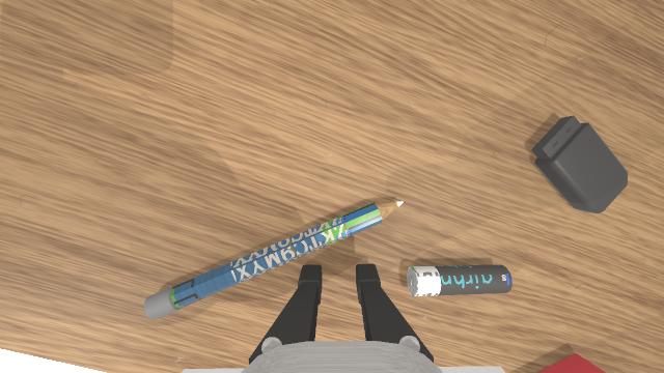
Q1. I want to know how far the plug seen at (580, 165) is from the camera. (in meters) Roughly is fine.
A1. 0.14

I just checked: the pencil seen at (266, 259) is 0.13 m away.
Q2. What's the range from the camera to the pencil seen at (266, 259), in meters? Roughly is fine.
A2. 0.13

